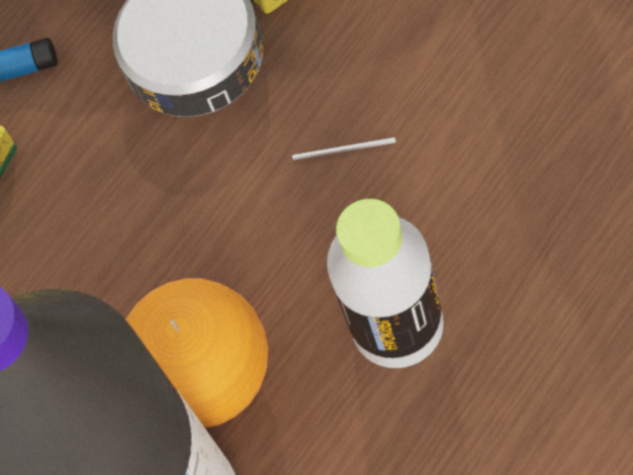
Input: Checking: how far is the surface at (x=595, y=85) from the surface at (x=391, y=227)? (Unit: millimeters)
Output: 216
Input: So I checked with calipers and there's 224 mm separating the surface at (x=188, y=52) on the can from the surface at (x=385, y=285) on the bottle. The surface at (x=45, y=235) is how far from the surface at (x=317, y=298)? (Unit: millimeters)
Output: 167
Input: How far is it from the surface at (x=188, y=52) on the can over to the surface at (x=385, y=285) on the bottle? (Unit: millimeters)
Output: 224
